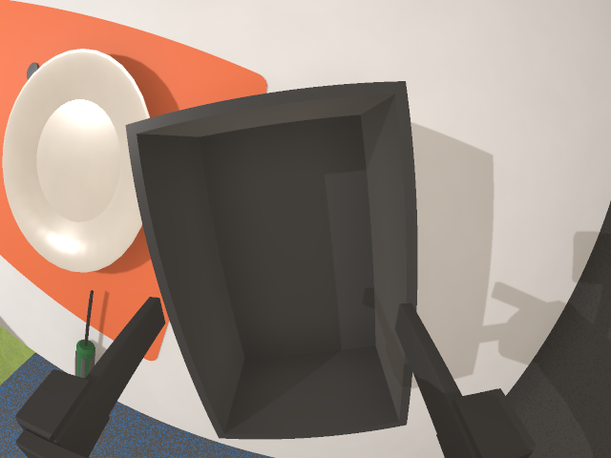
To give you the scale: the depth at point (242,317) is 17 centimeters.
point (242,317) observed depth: 17 centimeters
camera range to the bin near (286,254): 16 centimeters
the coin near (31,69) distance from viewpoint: 12.9 centimeters
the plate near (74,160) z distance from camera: 14.5 centimeters
